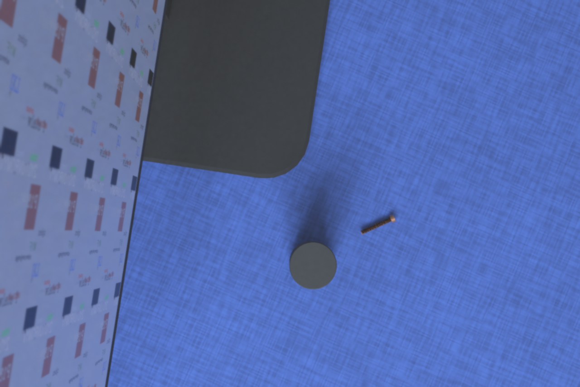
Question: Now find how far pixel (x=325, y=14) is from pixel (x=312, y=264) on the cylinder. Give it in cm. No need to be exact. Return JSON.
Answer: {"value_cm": 15}

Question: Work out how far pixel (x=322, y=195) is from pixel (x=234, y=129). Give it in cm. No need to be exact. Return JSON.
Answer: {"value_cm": 6}

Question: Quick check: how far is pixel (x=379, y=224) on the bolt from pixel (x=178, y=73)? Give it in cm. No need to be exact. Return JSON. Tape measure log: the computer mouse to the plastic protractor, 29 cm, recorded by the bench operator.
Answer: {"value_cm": 15}

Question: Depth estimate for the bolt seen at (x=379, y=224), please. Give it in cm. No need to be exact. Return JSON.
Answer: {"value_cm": 56}

